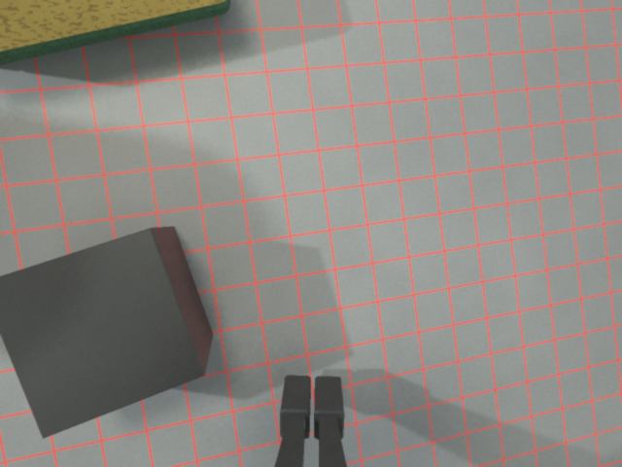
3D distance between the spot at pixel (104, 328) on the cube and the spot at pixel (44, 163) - 0.058 metres
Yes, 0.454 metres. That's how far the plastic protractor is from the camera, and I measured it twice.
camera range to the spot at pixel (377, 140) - 0.133 metres
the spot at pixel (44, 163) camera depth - 0.115 metres
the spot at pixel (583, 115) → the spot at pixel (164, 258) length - 0.15 metres
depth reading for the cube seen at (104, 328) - 0.086 metres
